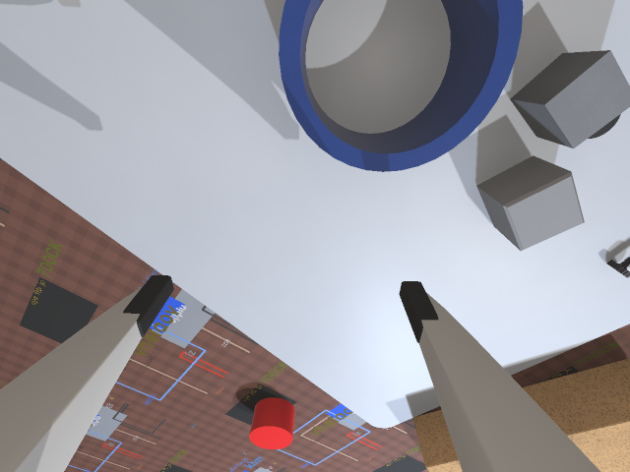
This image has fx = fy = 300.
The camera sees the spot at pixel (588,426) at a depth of 246 mm.
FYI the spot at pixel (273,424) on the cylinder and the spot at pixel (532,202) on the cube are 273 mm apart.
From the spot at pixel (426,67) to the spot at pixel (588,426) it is 300 mm.
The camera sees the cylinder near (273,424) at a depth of 278 mm.
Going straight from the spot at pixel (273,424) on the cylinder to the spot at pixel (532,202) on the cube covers 273 mm.
